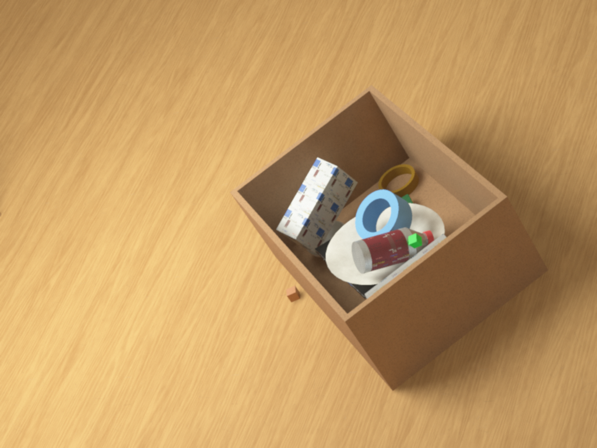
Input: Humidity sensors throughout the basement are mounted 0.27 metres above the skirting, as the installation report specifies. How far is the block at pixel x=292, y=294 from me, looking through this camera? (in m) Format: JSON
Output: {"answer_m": 3.56}
